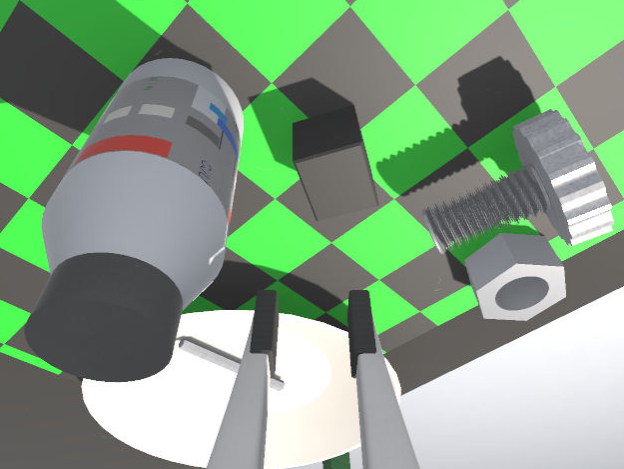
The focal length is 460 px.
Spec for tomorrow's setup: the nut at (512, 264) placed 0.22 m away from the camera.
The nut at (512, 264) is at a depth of 0.203 m.
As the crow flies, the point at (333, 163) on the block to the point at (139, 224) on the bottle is 0.073 m.
